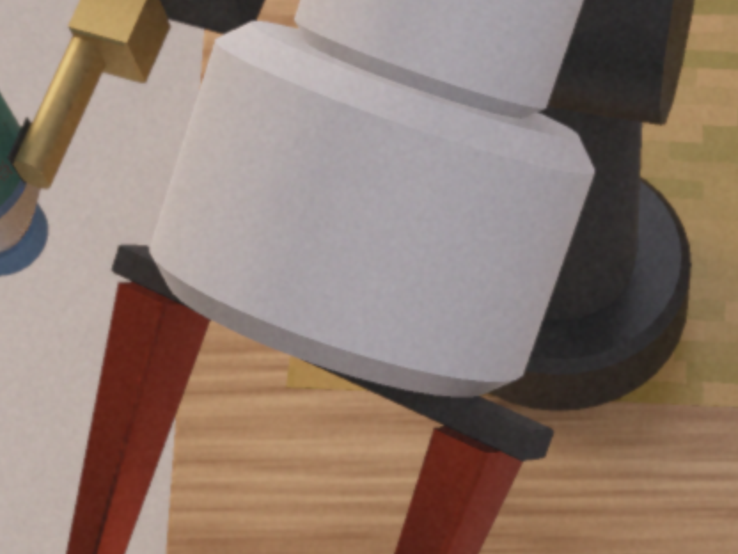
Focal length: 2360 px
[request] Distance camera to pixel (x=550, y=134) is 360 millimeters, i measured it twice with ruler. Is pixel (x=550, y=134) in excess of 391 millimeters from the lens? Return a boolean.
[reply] false
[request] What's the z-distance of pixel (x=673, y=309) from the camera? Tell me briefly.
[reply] 750 millimeters.
